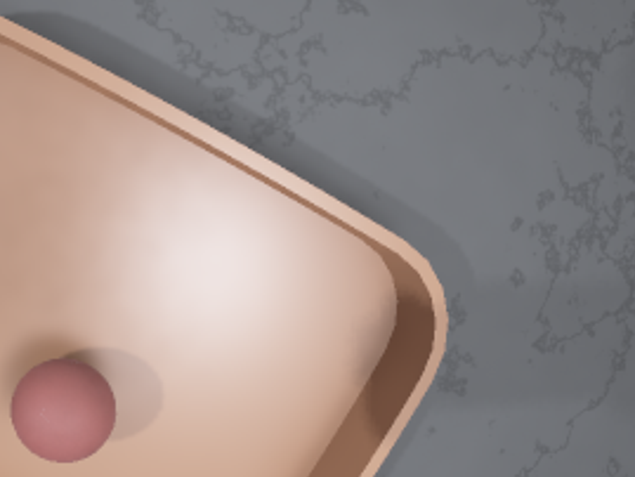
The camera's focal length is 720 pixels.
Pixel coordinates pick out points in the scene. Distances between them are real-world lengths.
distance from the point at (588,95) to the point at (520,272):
9 centimeters
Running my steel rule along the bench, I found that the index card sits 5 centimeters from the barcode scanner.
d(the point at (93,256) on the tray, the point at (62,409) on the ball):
6 centimeters
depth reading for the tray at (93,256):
26 centimeters
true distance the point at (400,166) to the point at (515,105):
7 centimeters
